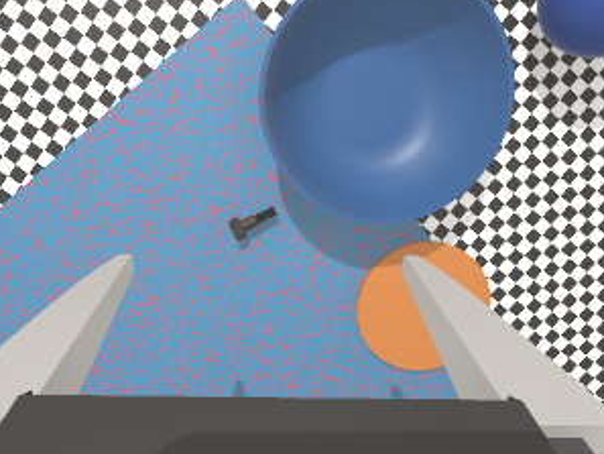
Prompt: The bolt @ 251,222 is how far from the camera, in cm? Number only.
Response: 28

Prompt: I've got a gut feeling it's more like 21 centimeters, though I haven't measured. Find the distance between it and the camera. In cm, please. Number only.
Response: 28

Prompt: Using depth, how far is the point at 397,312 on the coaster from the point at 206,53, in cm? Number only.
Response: 20.9

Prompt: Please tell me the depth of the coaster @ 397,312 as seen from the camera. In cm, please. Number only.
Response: 31.5

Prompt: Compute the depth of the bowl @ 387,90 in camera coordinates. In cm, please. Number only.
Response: 28.2

